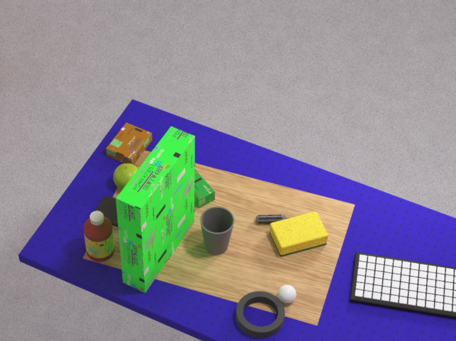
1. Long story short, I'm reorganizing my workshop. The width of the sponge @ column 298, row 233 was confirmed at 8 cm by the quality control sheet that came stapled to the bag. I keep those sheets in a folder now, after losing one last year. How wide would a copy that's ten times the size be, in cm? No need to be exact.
80
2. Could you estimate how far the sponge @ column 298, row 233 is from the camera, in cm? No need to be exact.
243
